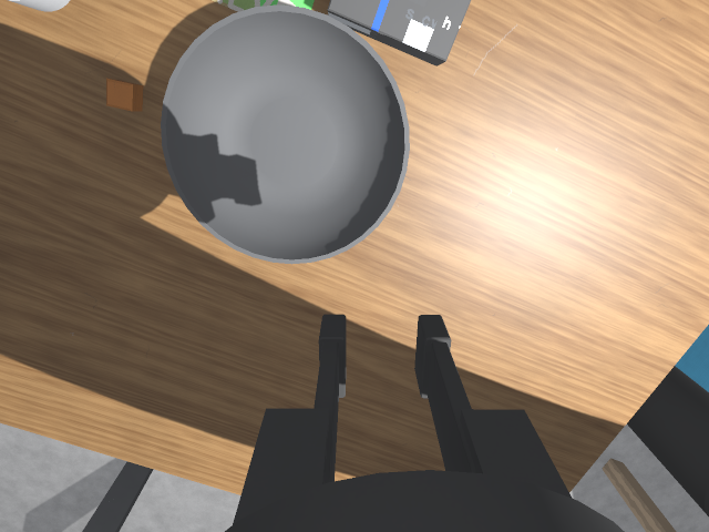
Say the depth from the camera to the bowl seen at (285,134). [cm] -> 28
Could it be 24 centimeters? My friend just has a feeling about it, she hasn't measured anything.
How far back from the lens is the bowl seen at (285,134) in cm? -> 28
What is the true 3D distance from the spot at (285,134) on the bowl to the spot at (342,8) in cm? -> 8
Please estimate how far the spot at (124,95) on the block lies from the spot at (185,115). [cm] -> 4
